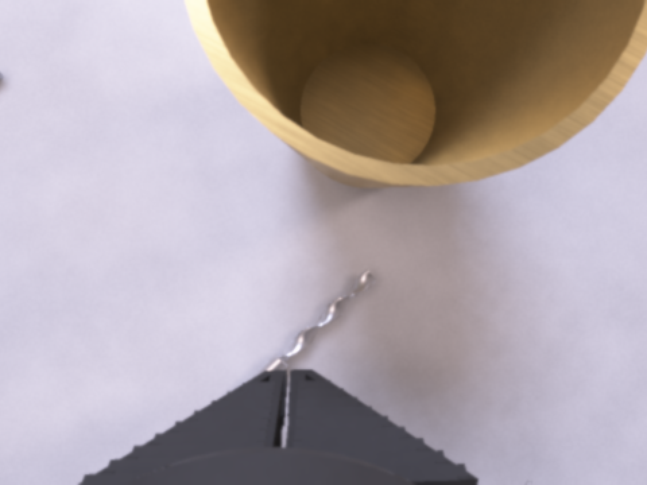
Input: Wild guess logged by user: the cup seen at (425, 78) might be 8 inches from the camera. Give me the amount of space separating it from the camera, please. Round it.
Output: 6 inches
